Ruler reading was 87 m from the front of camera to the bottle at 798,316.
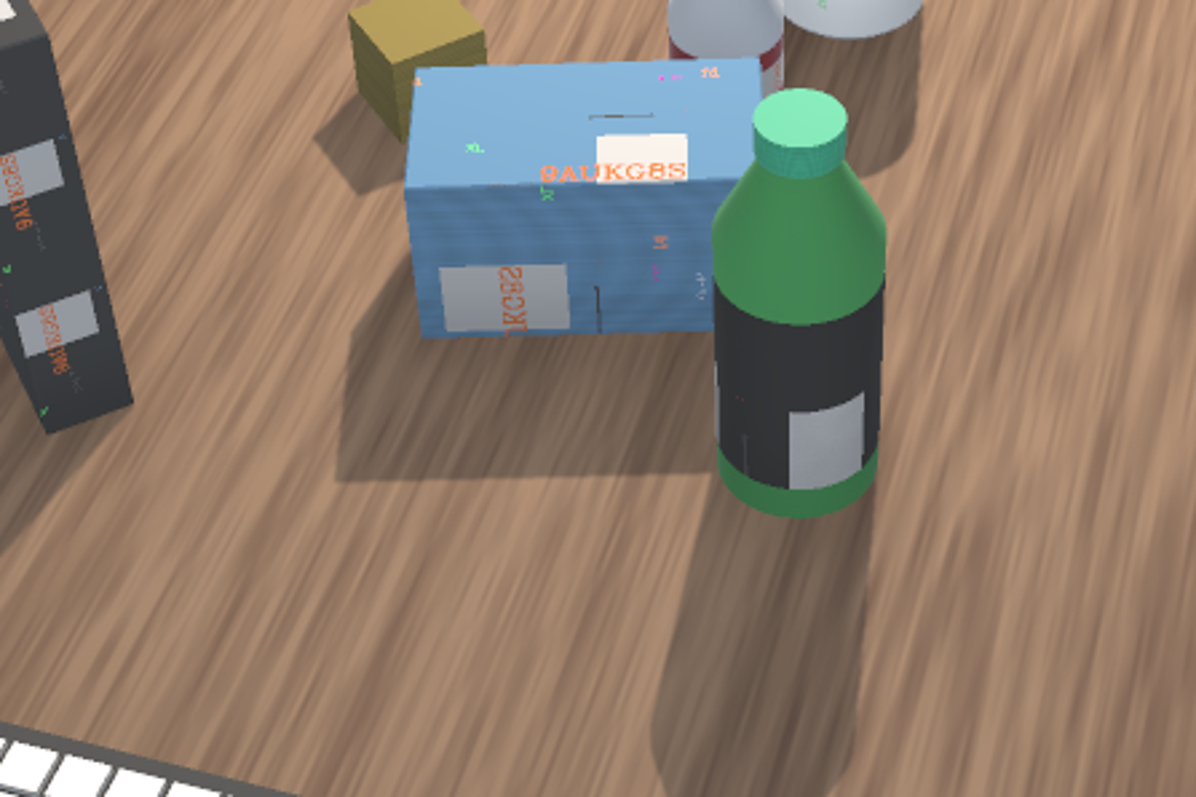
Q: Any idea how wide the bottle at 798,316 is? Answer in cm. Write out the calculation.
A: 87 m can't be right, so I'll go by the picture.
Distance ≈ 87.3 cm
Endpoints: (715, 303), (884, 303)
Size in pixels = 884 - 715 = 169 px
Focal length ≈ 2620 px
True size = distance · size in pixels / focal length = 87.3 · 169 / 2620 = 5.6 cm
